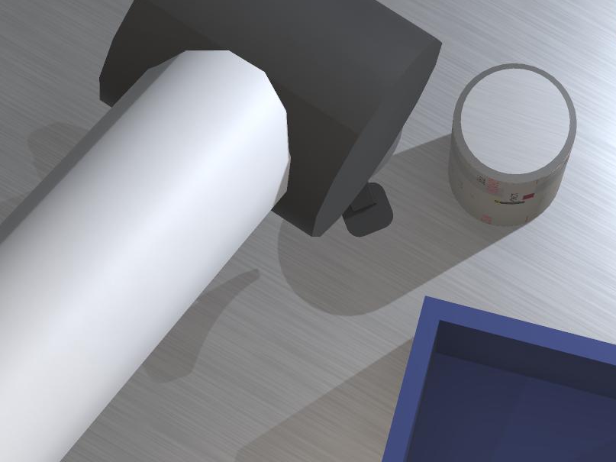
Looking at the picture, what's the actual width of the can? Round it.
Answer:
about 6 centimetres
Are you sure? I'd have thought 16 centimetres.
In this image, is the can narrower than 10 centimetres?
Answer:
yes
